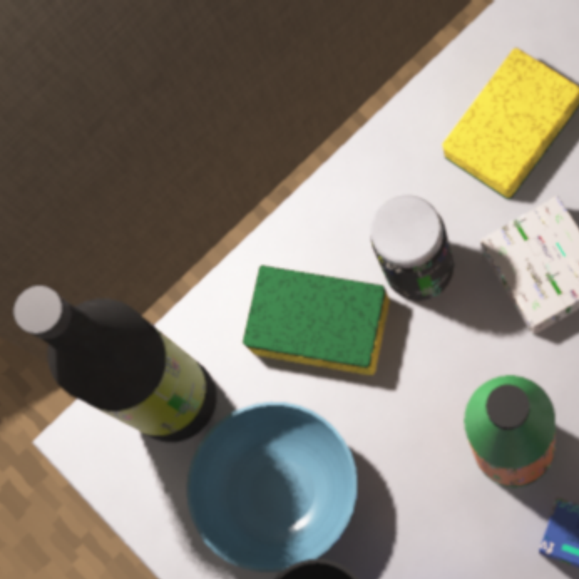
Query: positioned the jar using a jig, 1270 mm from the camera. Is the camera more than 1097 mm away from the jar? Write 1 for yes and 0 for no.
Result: 1
